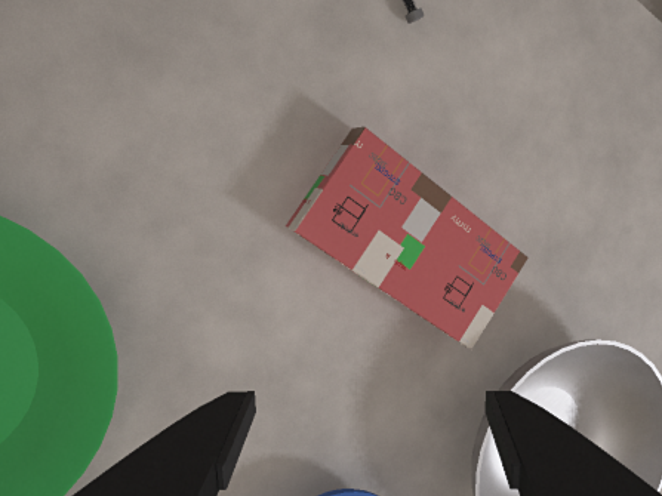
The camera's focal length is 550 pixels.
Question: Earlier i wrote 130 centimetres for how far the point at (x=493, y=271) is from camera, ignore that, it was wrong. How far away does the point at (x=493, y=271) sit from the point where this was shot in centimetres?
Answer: Depth: 39.1 centimetres.

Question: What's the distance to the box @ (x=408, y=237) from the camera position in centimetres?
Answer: About 36.8 centimetres.

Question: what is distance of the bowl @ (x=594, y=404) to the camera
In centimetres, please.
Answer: About 46.3 centimetres.

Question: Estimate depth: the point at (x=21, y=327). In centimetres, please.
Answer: It's 33.4 centimetres away.

